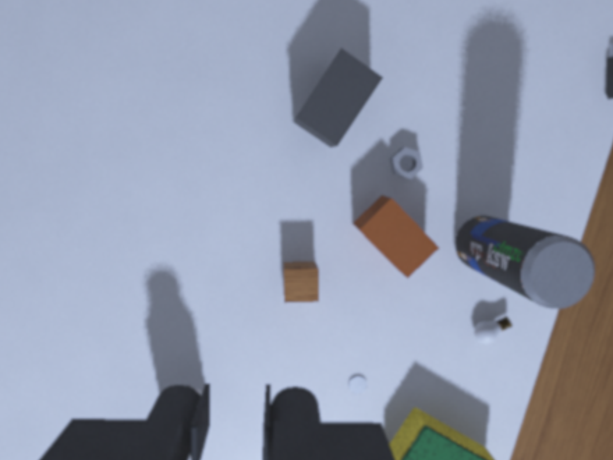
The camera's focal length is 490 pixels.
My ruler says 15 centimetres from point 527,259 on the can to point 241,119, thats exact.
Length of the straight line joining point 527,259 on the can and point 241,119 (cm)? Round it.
15 centimetres
